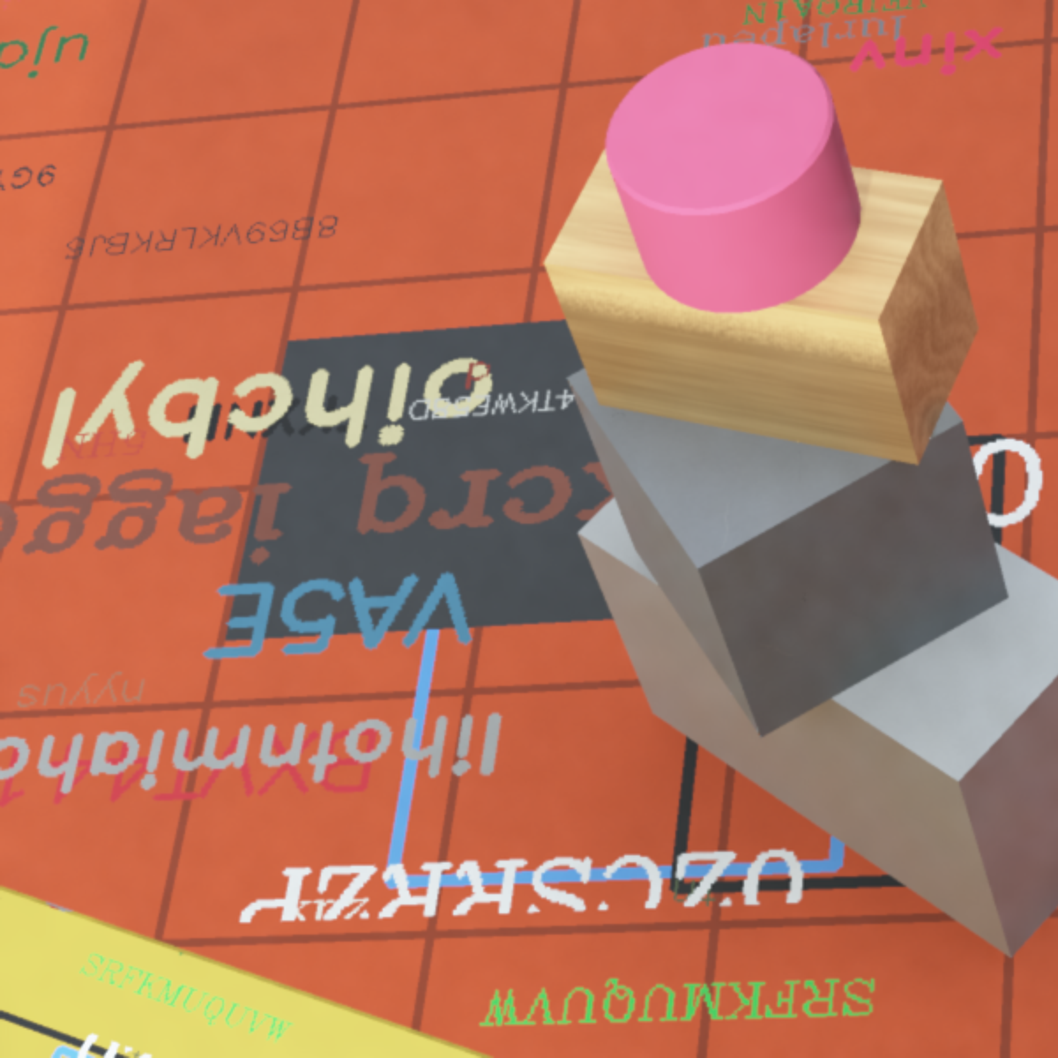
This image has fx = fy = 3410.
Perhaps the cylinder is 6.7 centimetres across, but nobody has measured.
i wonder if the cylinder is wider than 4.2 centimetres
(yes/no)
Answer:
No
